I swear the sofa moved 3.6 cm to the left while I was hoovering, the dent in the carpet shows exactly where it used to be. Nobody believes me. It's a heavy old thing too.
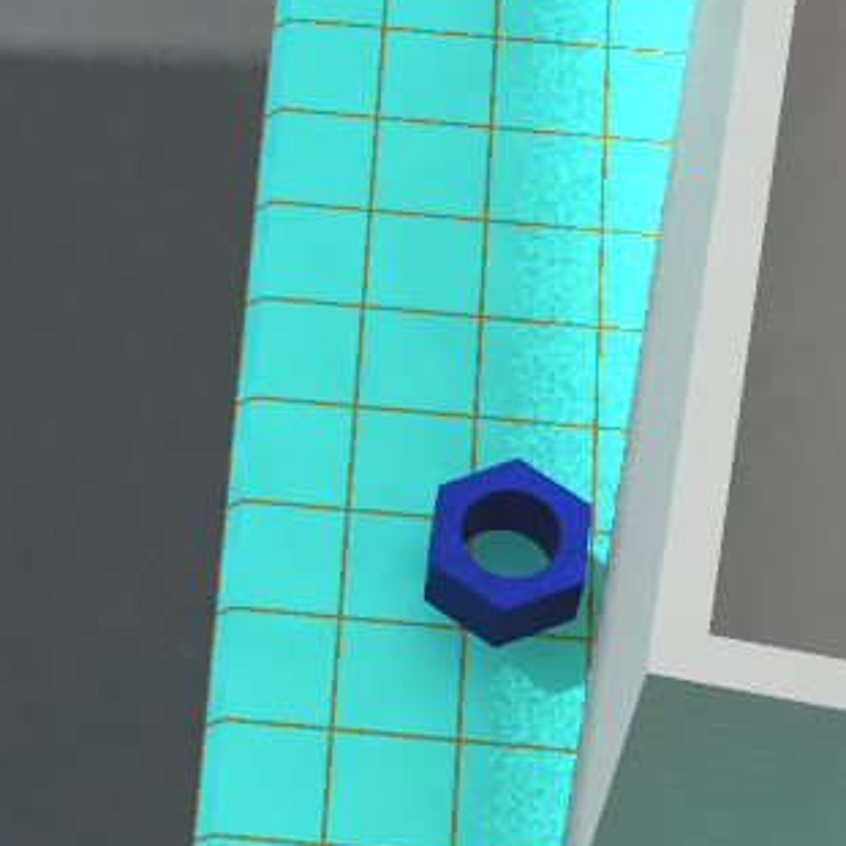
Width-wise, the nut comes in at 1.6 cm.
